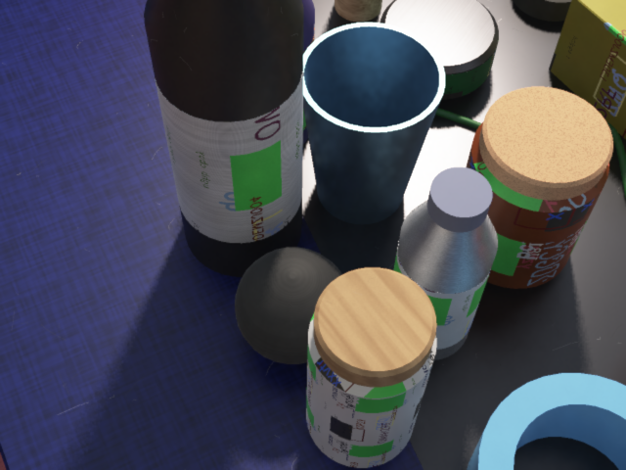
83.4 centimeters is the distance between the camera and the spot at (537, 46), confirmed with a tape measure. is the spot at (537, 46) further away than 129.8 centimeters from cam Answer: no
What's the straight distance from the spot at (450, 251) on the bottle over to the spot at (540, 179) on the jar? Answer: about 8.4 centimeters
